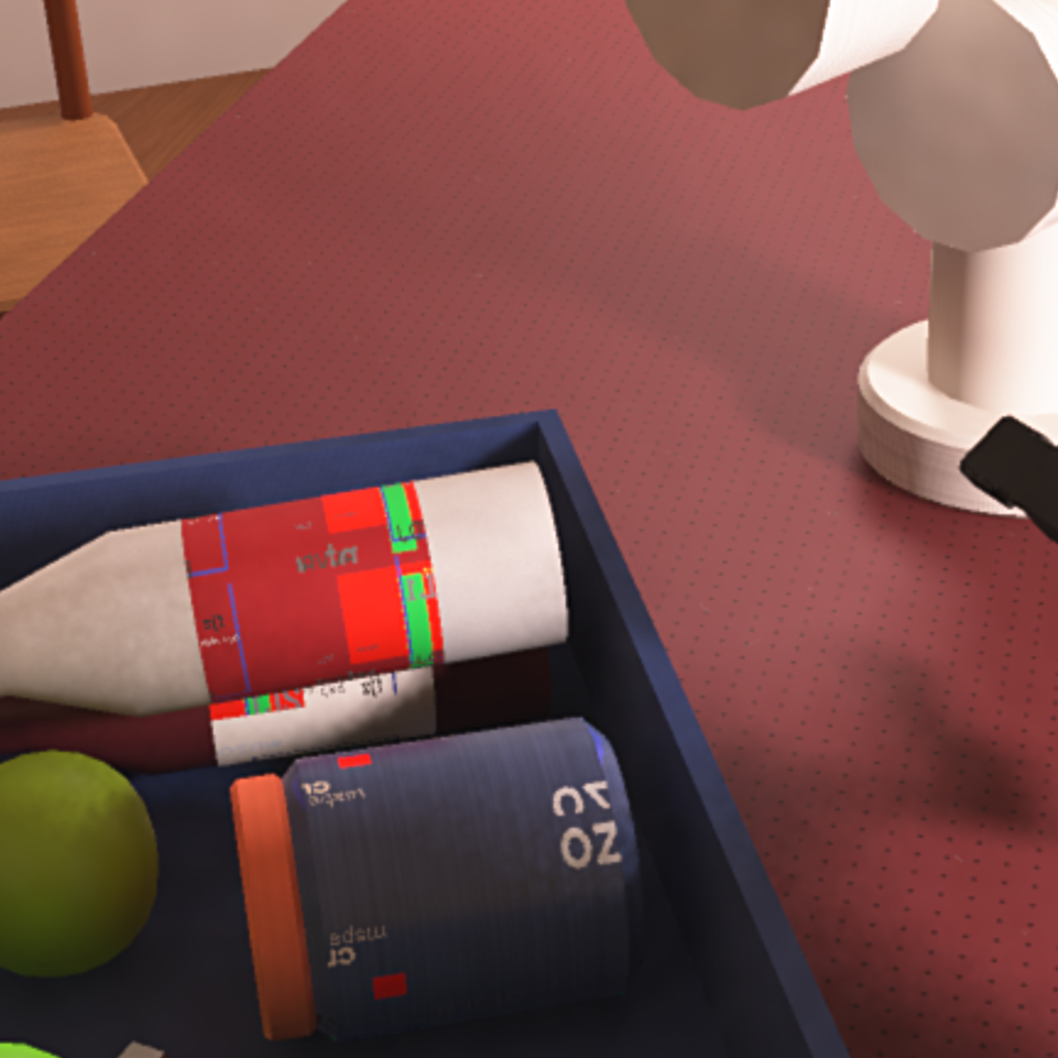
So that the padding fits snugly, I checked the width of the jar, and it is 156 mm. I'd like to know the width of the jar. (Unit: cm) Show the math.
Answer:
True size = 15.6 cm (as stated)
There's nothing to calculate: the width is 15.6 cm.
